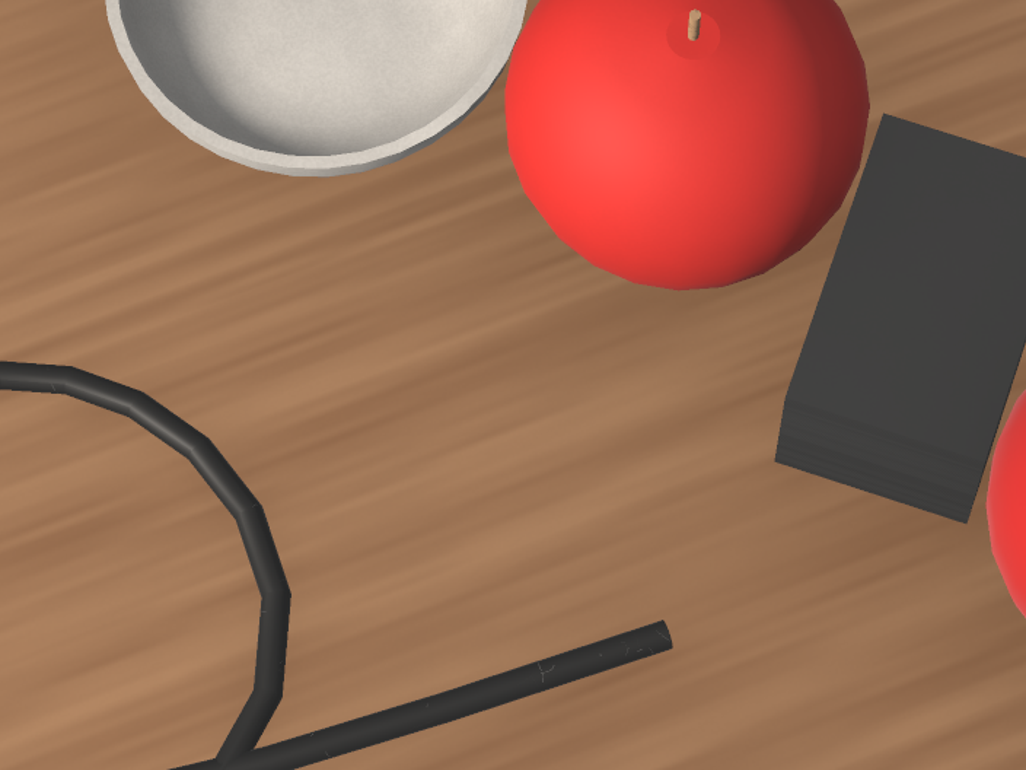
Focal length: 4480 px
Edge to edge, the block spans 5 cm.
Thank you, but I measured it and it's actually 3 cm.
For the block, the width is 3 cm.
